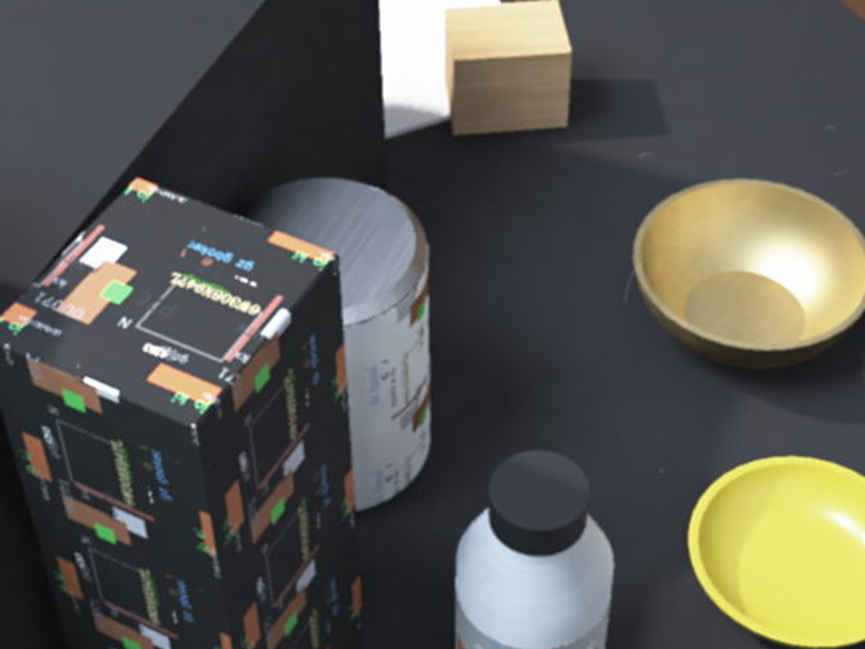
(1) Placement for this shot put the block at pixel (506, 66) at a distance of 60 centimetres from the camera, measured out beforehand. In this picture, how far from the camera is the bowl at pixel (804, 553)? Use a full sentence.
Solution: The camera sees the bowl at pixel (804, 553) at a depth of 49.6 centimetres.
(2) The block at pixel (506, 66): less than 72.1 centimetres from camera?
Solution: Yes
